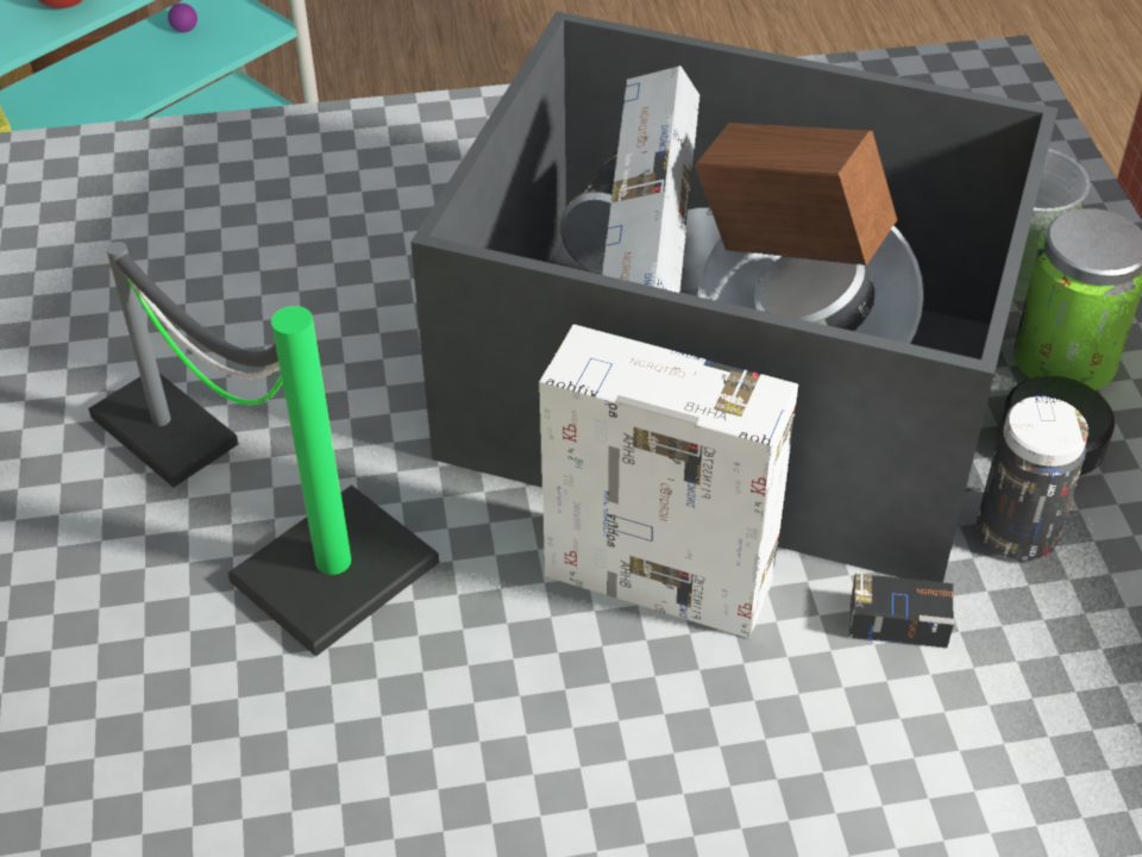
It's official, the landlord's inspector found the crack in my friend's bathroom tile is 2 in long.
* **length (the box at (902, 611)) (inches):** 2.8
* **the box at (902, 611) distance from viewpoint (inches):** 46.6
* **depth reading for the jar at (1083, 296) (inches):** 51
